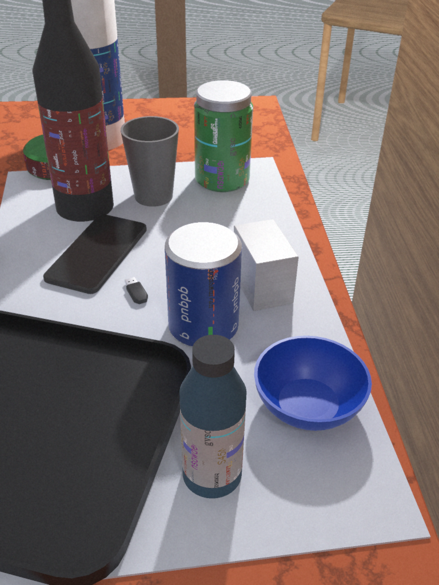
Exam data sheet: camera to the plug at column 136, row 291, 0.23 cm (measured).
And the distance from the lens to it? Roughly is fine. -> About 73 cm, going by the photo. Is 0.23 cm a typo?
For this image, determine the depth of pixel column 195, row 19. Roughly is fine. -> Around 359 cm.
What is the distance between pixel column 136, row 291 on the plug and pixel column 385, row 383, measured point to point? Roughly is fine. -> Around 73 cm.
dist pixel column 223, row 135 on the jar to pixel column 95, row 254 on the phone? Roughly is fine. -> Around 23 cm.
